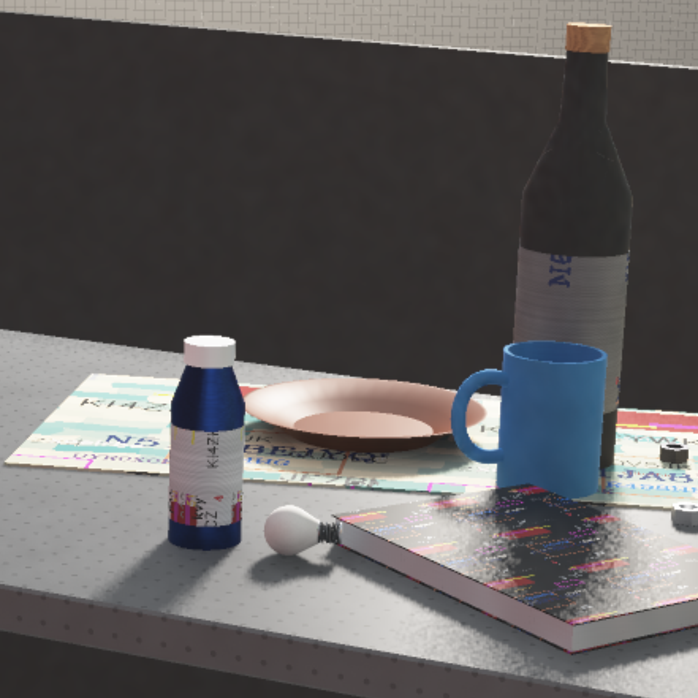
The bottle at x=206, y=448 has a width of 0.04 meters.
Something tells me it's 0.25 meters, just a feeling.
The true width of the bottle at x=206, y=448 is 0.04 meters.
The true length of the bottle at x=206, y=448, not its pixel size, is 0.13 meters.
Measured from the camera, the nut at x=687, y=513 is 1.44 meters away.
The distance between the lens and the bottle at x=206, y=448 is 1.33 meters.
